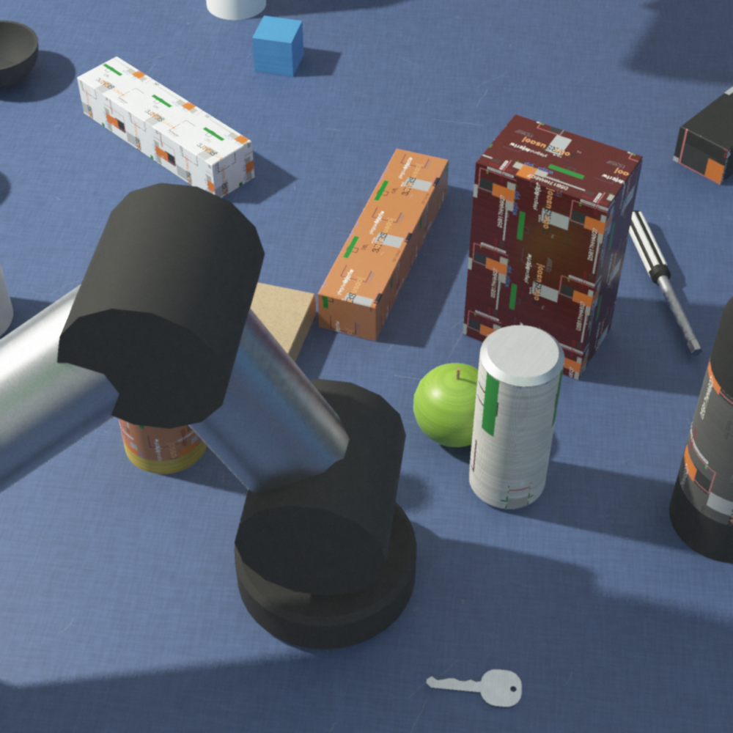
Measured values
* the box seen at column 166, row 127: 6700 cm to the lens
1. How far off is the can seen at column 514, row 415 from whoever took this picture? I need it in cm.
~84.2 cm
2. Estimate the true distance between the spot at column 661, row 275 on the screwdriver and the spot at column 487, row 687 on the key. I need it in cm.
~39.3 cm
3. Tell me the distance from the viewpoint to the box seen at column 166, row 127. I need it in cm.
That 6700 cm doesn't fit this picture. I'd estimate 114.5 cm.
